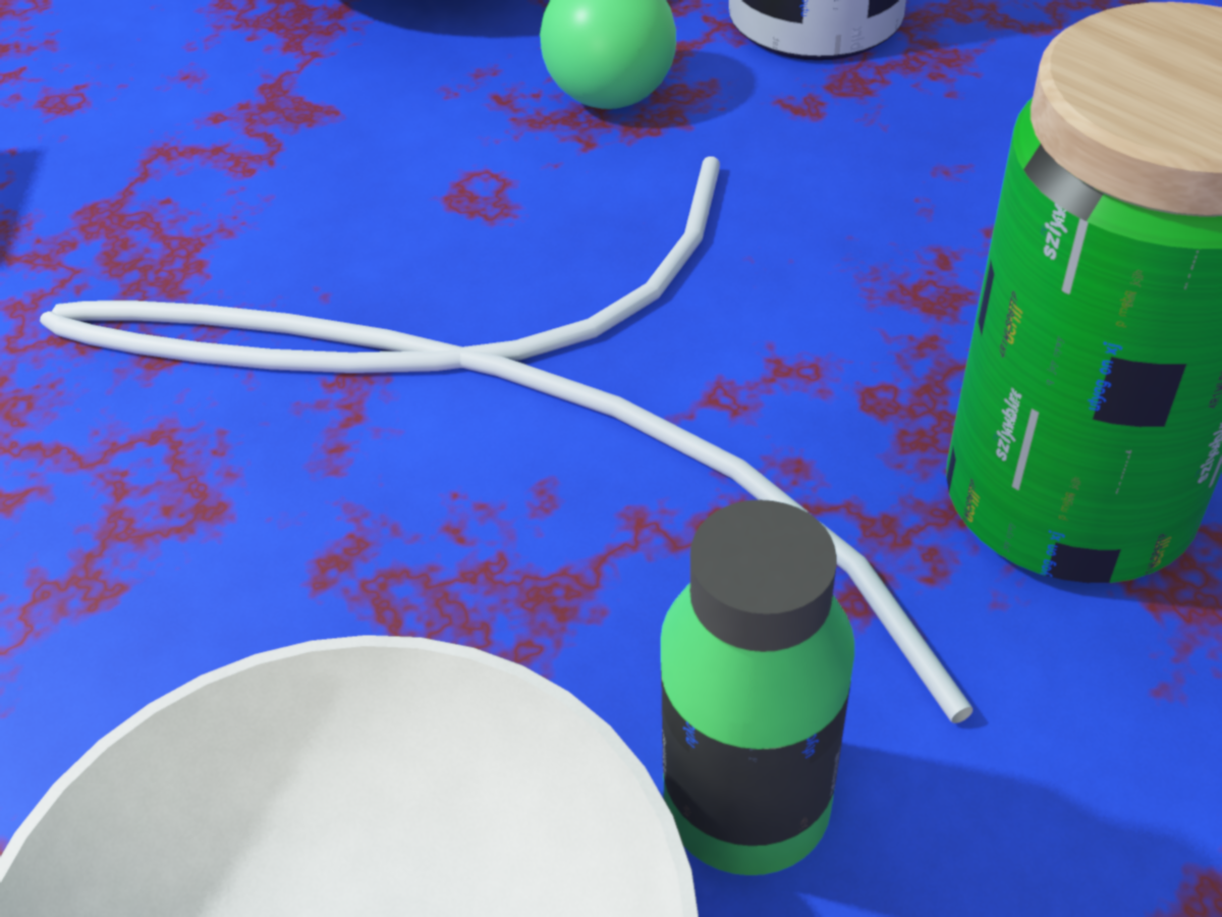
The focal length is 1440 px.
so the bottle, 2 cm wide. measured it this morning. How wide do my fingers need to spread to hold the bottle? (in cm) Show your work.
Actual span ~ 2.0 cm (as stated)
Answer: 2.0 cm
